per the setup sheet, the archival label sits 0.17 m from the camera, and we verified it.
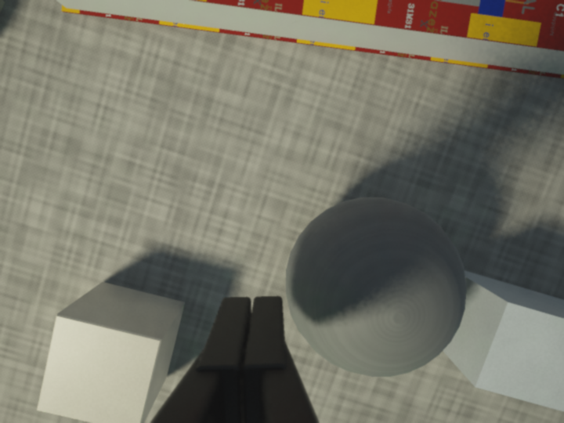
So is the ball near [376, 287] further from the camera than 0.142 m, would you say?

No

